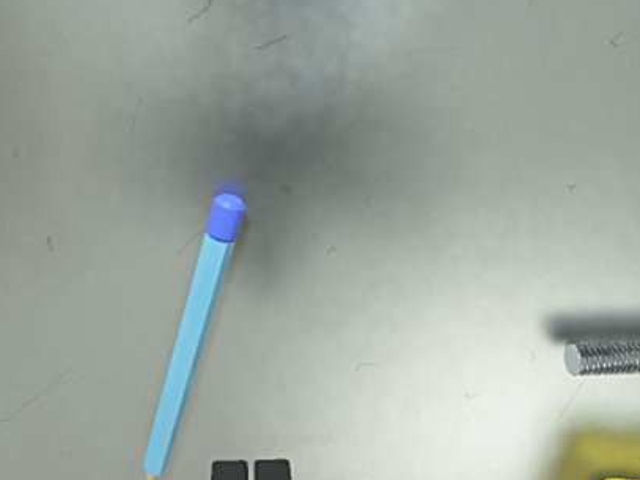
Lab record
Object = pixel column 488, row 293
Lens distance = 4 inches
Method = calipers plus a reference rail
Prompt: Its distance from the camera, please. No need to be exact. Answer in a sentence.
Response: The answer is 4 inches.

